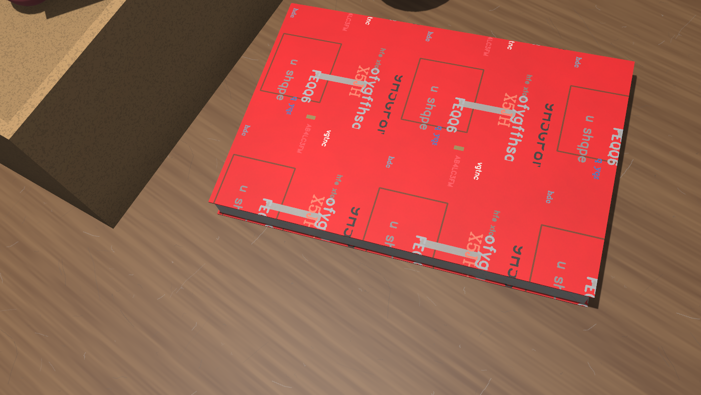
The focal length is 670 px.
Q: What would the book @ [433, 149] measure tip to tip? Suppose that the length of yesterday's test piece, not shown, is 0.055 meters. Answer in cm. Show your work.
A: Distance from the camera ≈ 41.9 cm
Edge pixels: (242, 121), (613, 184)
Size in the image = √((613 - 242)² + (184 - 121)²) = 376 px
True size = distance from the camera · size in the image / focal length = 41.9 · 376 / 670 = 23.5 cm
